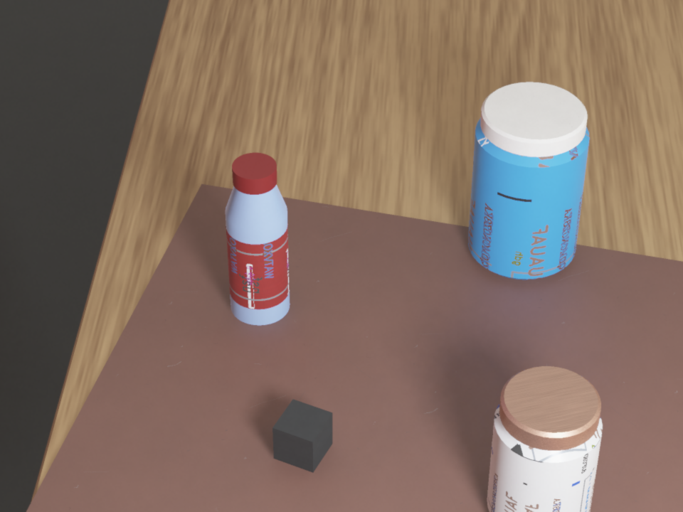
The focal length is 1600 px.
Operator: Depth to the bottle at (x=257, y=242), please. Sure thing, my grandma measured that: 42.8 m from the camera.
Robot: Roughly 42.8 inches. The 42.8 m figure must have the wrong number or unit.
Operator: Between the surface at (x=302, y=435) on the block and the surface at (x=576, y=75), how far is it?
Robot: 20.1 inches.
